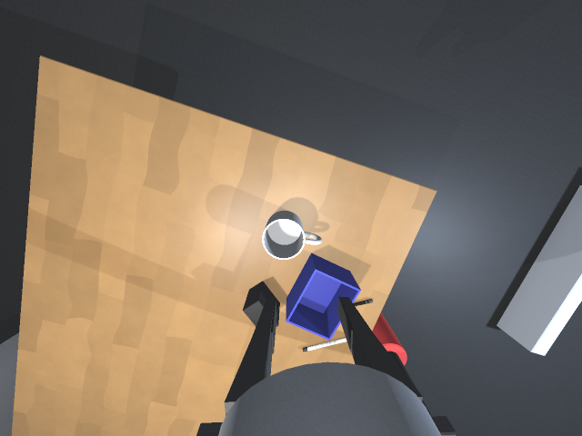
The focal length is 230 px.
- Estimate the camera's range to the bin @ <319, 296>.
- That's 20.7 inches.
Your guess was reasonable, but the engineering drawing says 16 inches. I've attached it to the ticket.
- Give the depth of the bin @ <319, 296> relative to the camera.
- I'll go with the given 16 inches.
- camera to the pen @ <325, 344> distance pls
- 16.7 inches from the camera.
